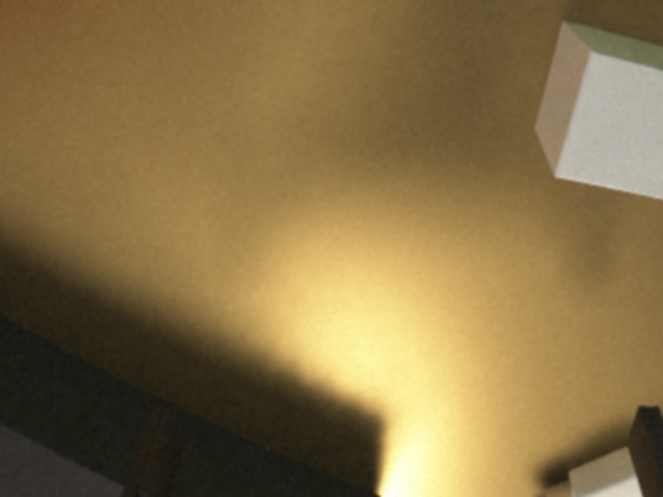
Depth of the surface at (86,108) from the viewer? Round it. Close to 6 inches.
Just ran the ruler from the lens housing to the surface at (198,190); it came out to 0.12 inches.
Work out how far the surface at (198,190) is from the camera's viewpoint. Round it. About 6 inches, going by the photo. Is 0.12 inches a typo?
